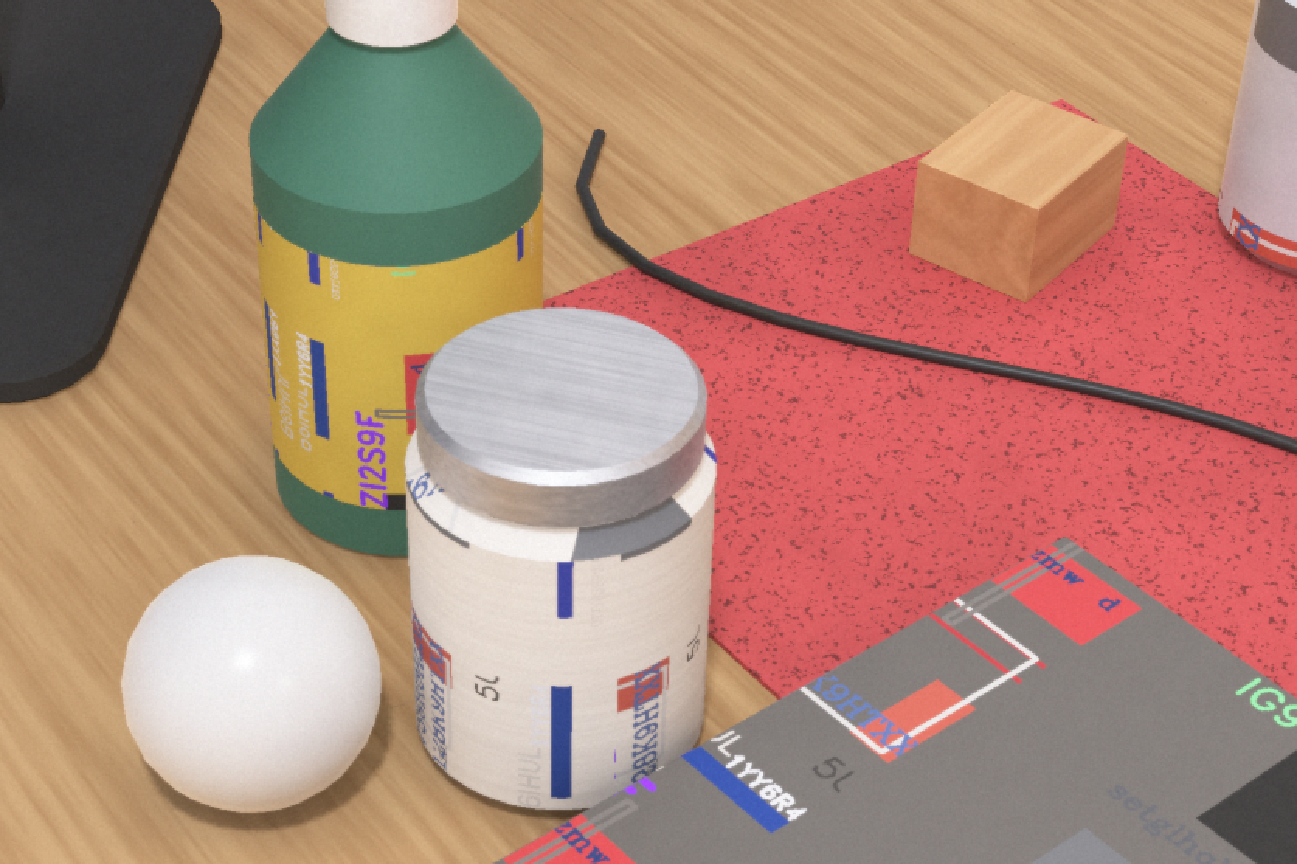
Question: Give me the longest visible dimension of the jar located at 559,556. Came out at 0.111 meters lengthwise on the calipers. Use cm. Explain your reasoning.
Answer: Real size = 11.1 cm (given)
No estimate is needed, so the answer is 11.1 cm.
